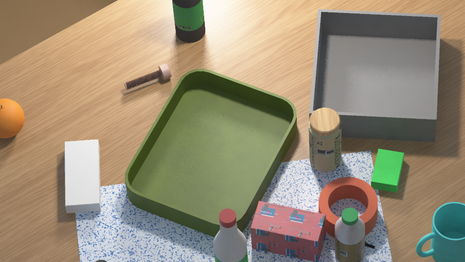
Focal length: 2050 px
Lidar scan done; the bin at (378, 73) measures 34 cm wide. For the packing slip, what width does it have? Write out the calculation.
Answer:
Actual size ≈ 34.0 cm (as stated)
There's nothing to calculate: the width is 34.0 cm.
